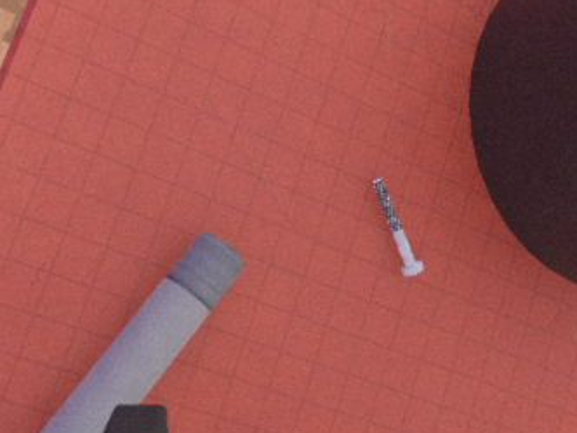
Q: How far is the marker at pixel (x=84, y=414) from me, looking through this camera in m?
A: around 0.16 m
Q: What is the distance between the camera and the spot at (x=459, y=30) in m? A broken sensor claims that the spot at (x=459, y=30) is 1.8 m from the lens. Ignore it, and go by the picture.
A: around 0.22 m
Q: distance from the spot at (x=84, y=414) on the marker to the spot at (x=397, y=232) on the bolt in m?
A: around 0.09 m
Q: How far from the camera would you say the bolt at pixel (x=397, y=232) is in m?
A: around 0.2 m
